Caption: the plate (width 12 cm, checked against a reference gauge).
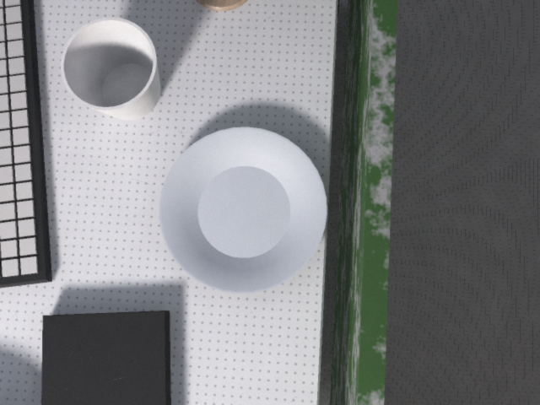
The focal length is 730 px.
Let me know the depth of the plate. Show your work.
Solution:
Actual size = 12.0 cm (given)
Opposite edges: (183, 270), (301, 151)
Size in pixels = sqrt((301 - 183)^2 + (270 - 151)^2) = 168 px
Distance = focal length * actual size / size in pixels = 730 * 12.0 / 168 = 52.1 cm
